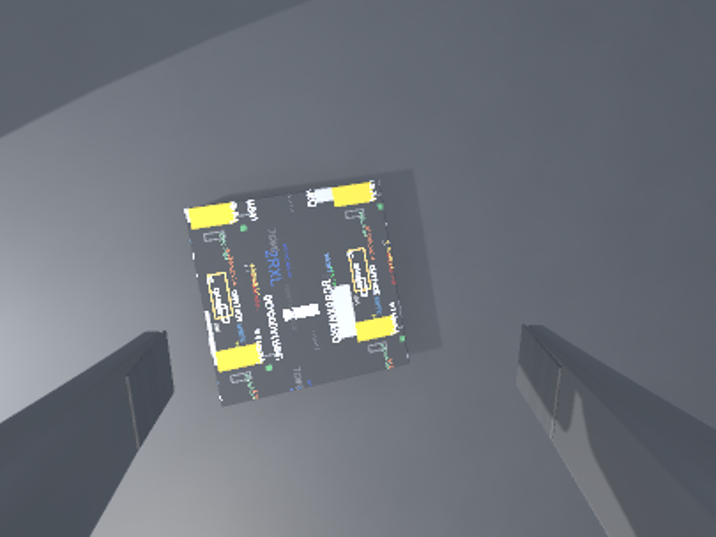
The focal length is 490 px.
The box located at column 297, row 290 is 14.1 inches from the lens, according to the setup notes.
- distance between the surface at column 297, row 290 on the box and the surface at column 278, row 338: 1.5 inches.
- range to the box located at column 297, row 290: 14.1 inches.
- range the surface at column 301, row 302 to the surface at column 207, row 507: 6.9 inches.
